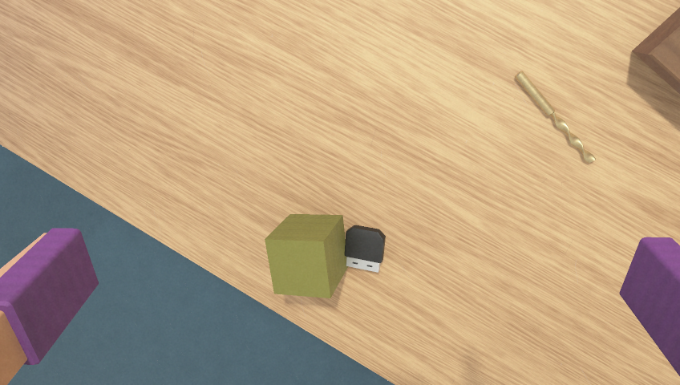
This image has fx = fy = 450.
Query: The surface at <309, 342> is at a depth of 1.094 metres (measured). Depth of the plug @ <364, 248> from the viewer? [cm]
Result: 32.8
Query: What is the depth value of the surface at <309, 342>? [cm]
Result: 109.4
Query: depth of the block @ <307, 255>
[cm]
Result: 30
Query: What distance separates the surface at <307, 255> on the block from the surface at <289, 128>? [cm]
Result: 9.1
